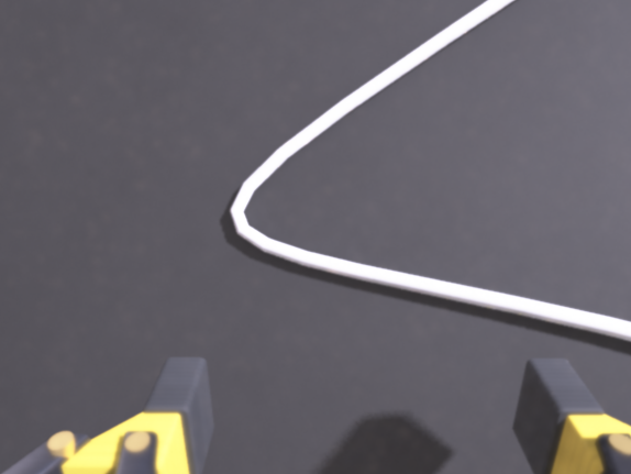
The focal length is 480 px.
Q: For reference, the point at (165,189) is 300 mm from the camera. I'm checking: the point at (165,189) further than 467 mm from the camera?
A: No
